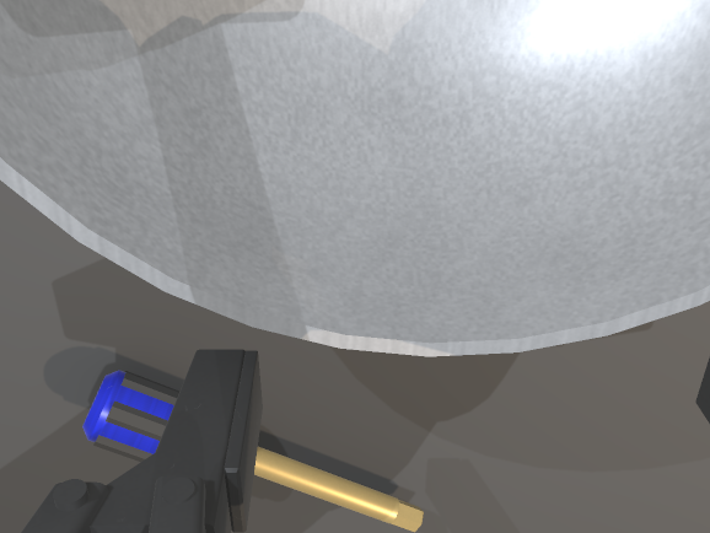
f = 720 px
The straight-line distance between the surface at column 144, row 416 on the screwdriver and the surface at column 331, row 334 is 104 mm.
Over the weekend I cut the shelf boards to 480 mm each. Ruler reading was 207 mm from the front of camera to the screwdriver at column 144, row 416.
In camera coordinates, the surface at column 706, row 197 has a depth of 135 mm.
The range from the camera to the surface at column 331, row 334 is 125 mm.
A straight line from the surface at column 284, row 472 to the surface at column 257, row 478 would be 26 mm long.
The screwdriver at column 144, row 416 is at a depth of 207 mm.
